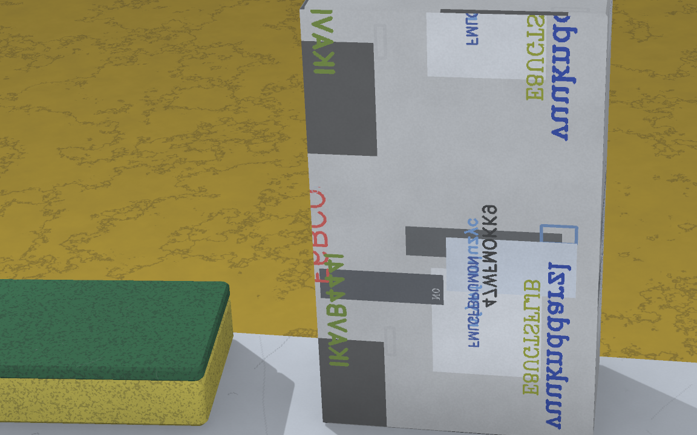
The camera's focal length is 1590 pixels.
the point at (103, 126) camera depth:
274 centimetres
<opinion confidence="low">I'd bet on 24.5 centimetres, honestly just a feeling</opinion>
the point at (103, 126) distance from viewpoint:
274 centimetres
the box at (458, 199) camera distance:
56.5 centimetres
